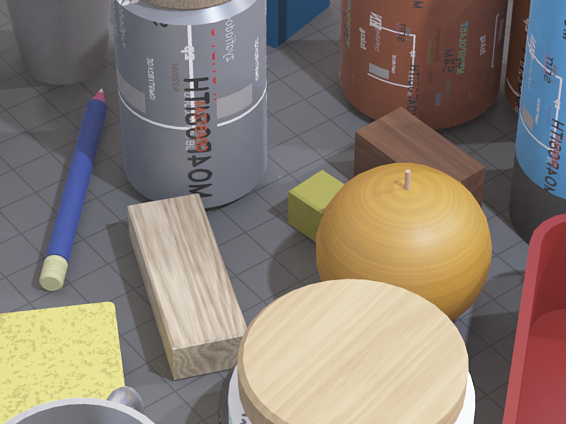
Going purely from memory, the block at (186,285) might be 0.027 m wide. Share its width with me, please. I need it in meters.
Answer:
0.038 m
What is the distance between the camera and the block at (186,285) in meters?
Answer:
0.844 m
